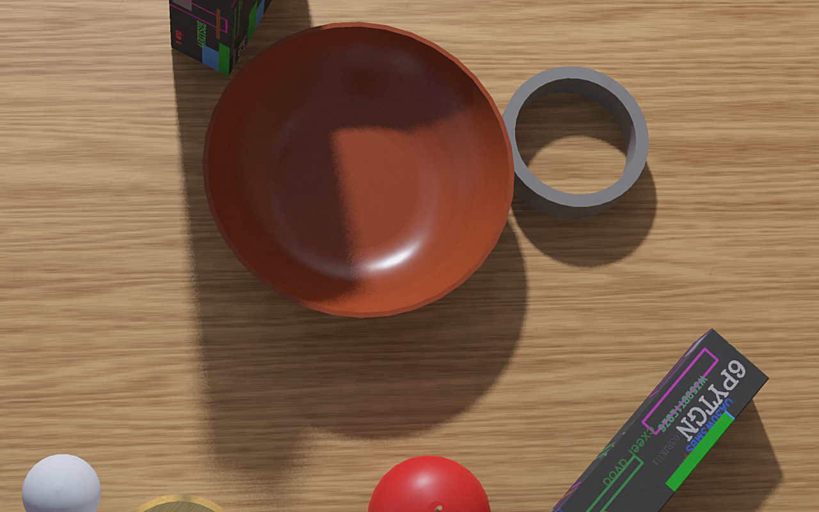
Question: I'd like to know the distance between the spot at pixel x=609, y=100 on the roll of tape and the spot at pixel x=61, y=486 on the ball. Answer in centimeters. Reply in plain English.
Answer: Roughly 40.8 centimeters.

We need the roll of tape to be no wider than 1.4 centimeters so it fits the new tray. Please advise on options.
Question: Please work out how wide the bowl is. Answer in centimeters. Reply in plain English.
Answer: Looks like 18.3 centimeters.

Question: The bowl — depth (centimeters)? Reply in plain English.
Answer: The camera is 98 centimeters from the bowl.

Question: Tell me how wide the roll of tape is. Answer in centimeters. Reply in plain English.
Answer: Around 8.7 centimeters across.

